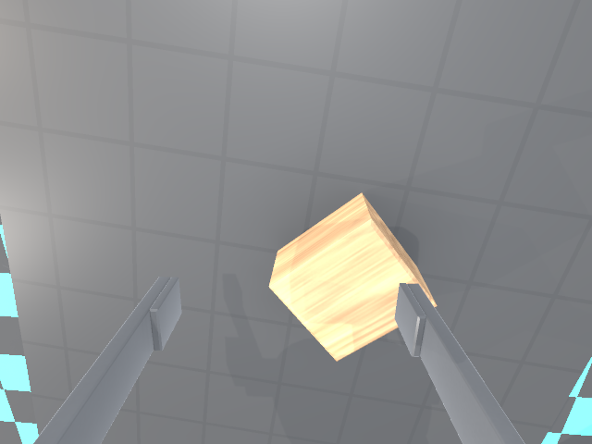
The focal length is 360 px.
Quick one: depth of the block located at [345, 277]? 13.2 cm
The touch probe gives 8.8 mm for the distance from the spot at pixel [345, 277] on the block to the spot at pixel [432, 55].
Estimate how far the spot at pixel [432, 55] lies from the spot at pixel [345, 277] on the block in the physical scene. That 8.8 mm doesn't fit this picture. I'd estimate 8.8 cm.
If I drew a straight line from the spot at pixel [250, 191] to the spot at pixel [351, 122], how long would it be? 5.1 cm
